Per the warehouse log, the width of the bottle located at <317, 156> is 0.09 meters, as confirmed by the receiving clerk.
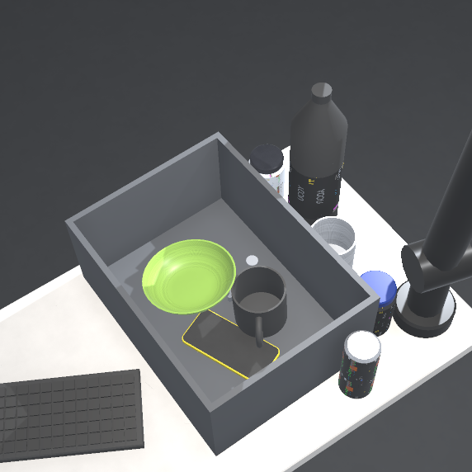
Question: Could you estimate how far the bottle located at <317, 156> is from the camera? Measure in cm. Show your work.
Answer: Physical span = 9.0 cm (from the question)
Opposite edges: (289, 153), (343, 155)
Span in pixels = √((343 − 289)² + (155 − 153)²) = 54 px
Focal length ≈ 860 px
Depth = focal length × physical span ÷ span in pixels = 860 × 9.0 ÷ 54 = 143.3 cm
